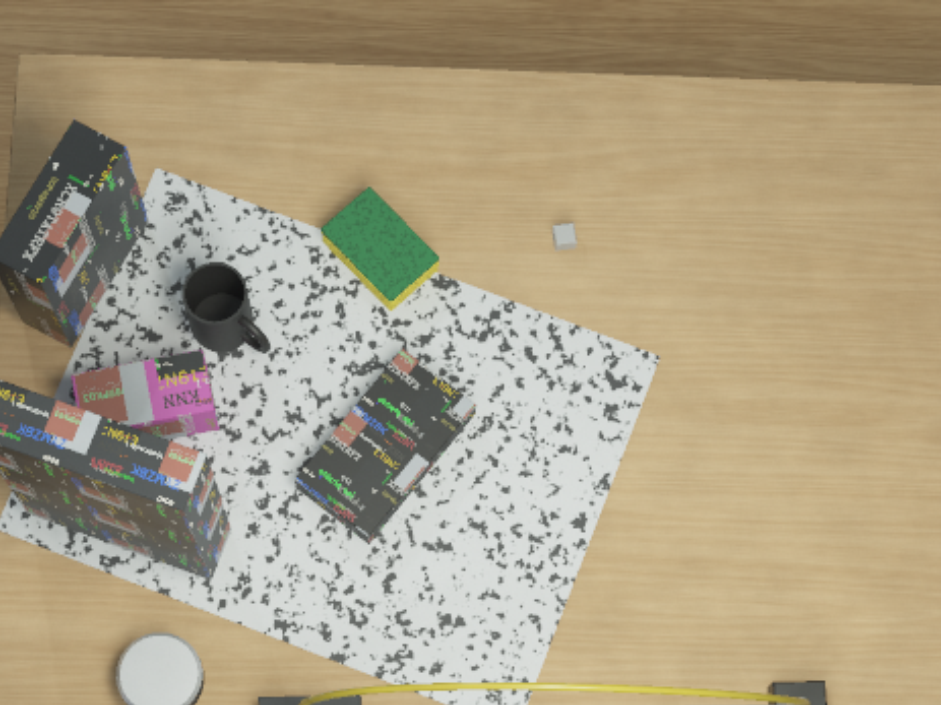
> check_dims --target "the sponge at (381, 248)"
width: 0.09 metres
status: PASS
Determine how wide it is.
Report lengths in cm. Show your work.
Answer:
Actual size = 9.0 cm (as stated)
There's nothing to calculate: the width is 9.0 cm.
